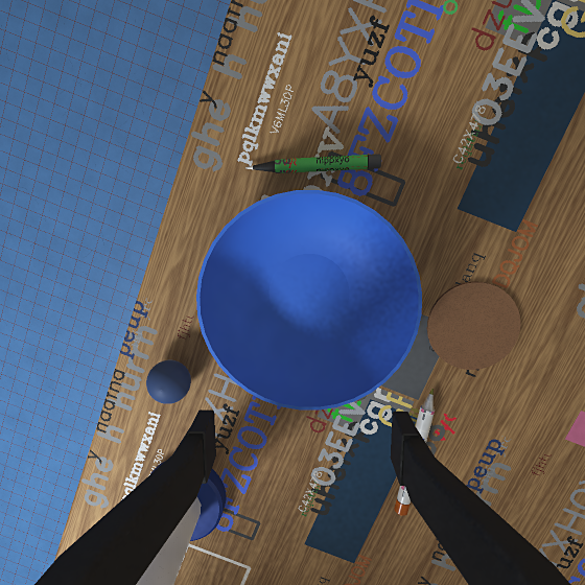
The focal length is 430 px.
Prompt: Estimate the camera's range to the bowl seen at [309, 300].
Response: 426mm

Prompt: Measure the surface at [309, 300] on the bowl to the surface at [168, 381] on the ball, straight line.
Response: 155mm

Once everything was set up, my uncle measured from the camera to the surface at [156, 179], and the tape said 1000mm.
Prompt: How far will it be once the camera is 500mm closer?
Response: 500mm

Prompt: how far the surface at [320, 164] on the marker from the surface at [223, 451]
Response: 298mm

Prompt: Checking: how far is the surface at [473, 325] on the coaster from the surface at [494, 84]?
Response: 209mm

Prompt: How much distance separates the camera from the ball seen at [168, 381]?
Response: 393mm

